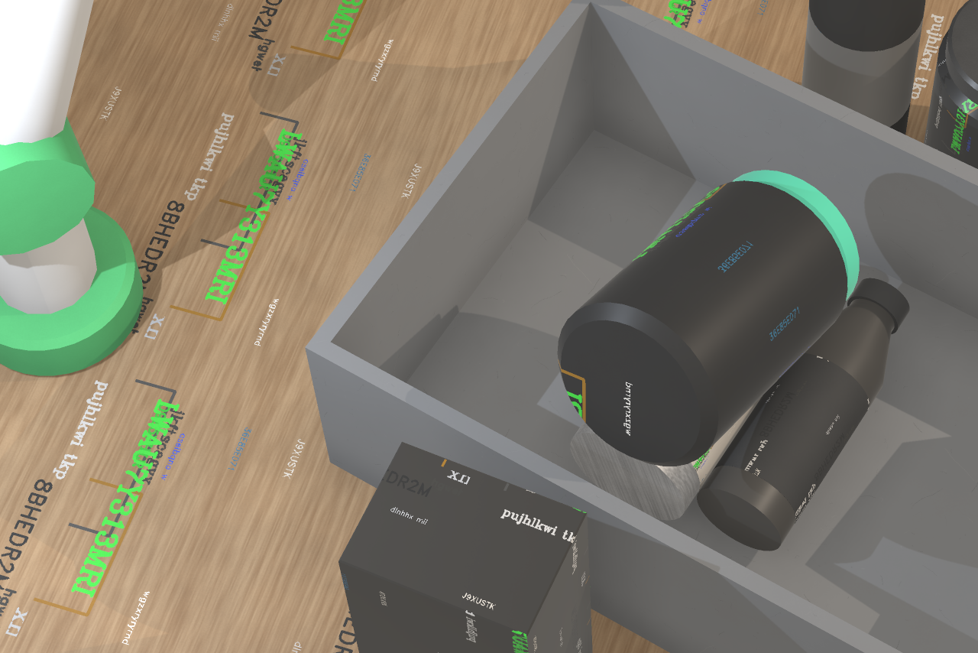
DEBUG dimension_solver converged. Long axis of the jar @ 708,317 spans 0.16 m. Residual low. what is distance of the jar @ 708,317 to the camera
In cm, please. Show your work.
True size = 16.0 cm (from the question)
Endpoints: (592, 430), (825, 196)
Apparent size = √((825 − 592)² + (430 − 196)²) = 330 px
Focal length ≈ 2620 px
Depth = focal length × true size / apparent size = 2620 × 16.0 / 330 = 127.0 cm
